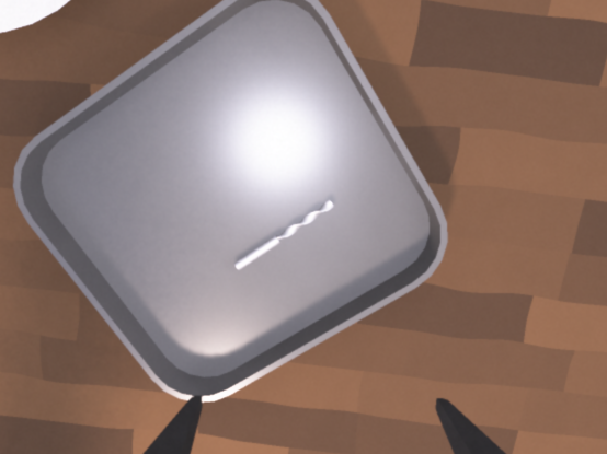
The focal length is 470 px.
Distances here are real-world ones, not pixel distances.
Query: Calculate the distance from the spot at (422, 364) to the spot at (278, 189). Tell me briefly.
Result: Roughly 17.9 cm.
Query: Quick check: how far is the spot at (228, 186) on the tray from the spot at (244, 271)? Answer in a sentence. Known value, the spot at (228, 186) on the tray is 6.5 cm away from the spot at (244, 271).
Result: That's given as 6.5 cm.
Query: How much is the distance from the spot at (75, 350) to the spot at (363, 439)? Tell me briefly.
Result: Straight line: 24.4 cm.
